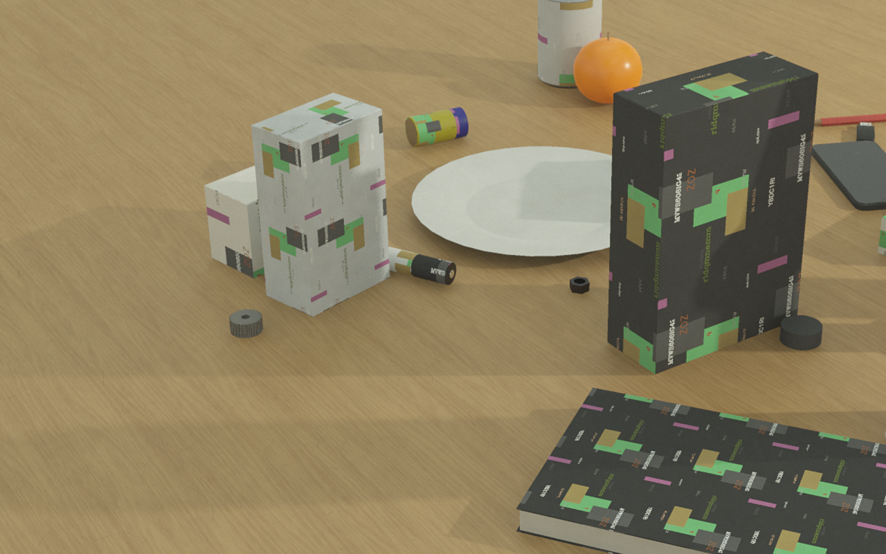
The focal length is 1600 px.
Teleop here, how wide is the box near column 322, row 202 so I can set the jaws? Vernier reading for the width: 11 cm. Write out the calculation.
True size = 11.0 cm (your figure)
Answer: 11.0 cm
